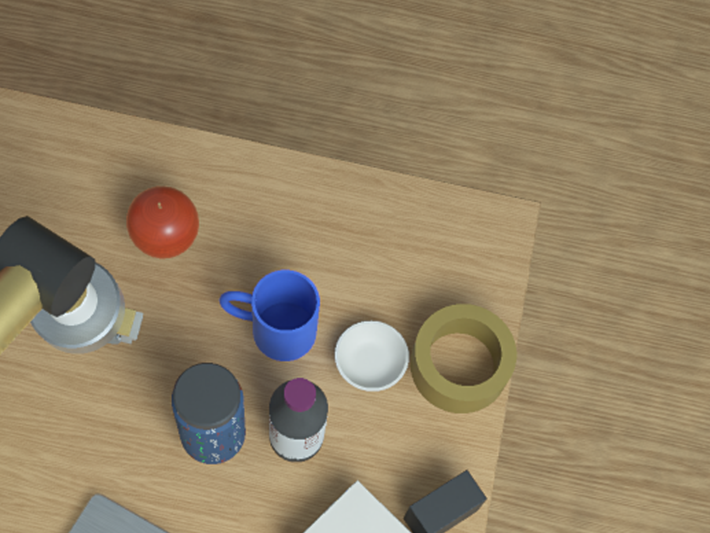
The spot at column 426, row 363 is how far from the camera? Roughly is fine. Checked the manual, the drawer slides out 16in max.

51in

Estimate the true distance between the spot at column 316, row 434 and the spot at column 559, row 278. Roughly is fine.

40in

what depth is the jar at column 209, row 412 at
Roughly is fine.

46in

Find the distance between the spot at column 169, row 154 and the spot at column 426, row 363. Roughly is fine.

15in

